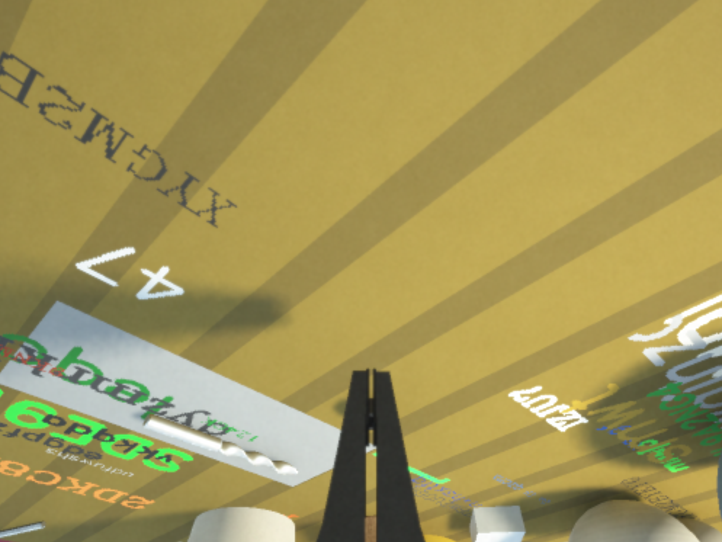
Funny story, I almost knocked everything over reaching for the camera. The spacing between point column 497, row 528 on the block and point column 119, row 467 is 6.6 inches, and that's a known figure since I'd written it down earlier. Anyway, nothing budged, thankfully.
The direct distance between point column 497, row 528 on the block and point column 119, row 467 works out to 6.6 inches.
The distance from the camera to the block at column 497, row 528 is 8.5 inches.
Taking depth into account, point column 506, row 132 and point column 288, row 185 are 1.7 inches apart.
